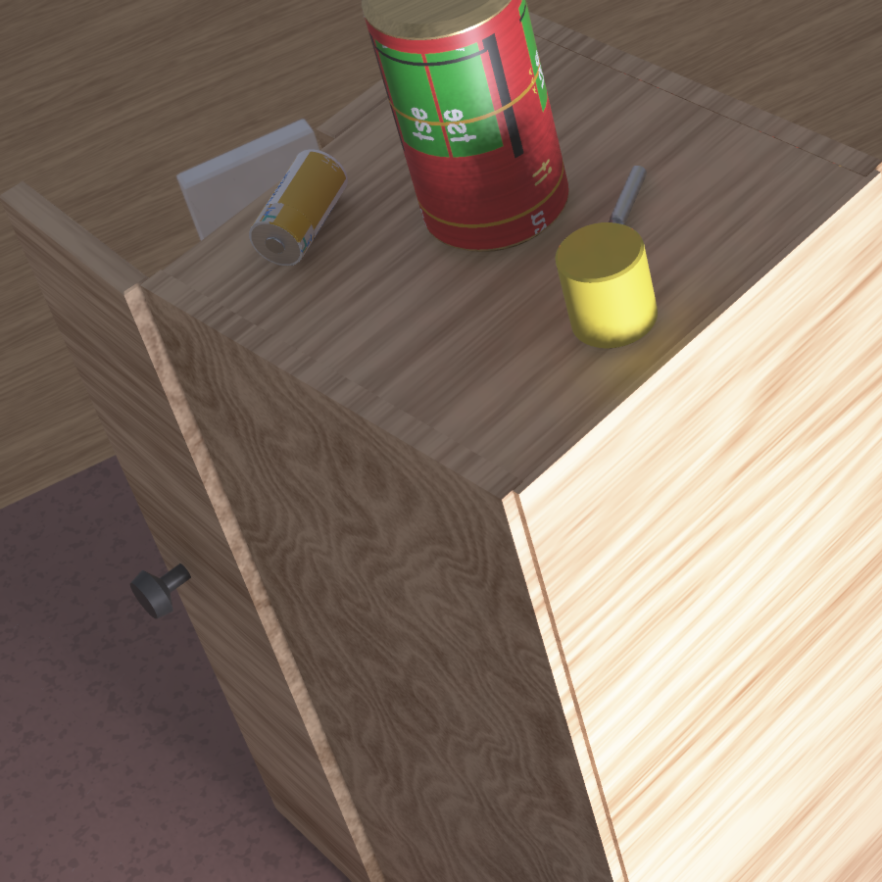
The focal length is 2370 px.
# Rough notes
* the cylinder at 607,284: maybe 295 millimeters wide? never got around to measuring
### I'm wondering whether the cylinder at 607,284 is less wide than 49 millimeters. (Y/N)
Y

